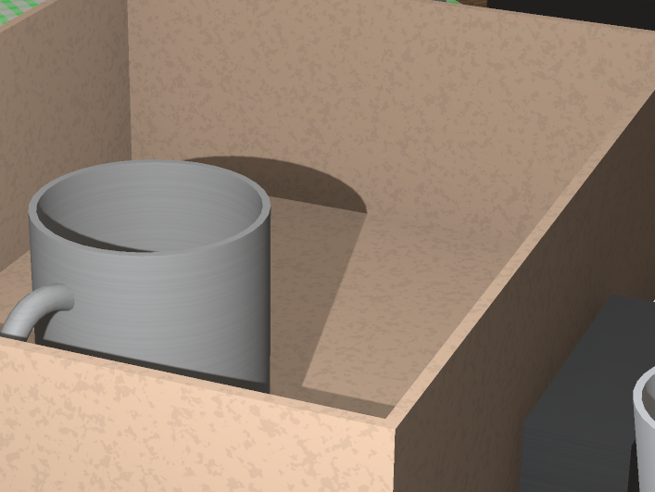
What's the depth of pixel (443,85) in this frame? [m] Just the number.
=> 0.99
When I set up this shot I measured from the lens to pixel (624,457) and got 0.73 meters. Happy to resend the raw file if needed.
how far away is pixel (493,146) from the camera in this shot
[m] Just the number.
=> 0.99
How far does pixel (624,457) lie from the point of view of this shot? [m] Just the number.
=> 0.73
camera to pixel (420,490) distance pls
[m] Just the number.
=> 0.64
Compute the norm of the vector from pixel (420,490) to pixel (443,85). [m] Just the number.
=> 0.39
